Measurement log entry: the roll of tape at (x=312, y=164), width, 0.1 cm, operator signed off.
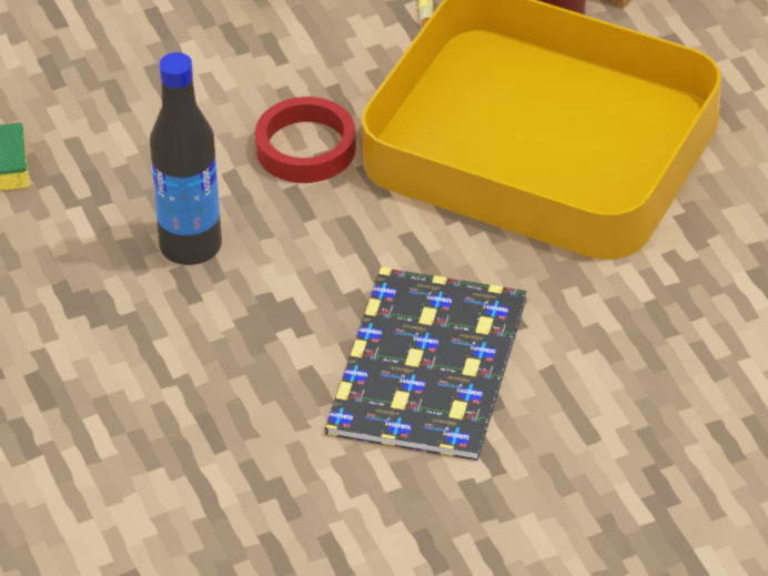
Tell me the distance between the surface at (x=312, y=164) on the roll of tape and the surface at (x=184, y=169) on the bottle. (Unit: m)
Around 0.19 m
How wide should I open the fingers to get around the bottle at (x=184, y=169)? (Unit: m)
Around 0.06 m
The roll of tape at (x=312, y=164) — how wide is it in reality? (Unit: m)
I think there's been a mix-up: it looks like 0.1 m, not 0.1 cm.
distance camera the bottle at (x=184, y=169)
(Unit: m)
Around 3.28 m
